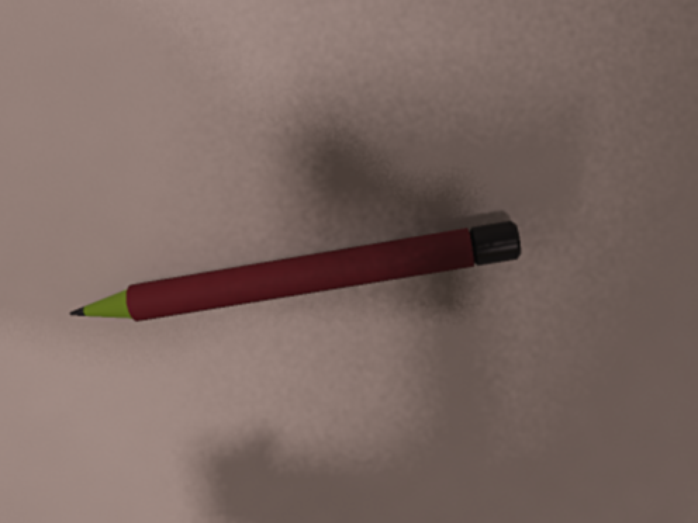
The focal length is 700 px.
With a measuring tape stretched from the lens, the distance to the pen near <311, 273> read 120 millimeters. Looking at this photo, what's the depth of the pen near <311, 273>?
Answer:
120 millimeters
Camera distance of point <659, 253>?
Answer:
122 millimeters
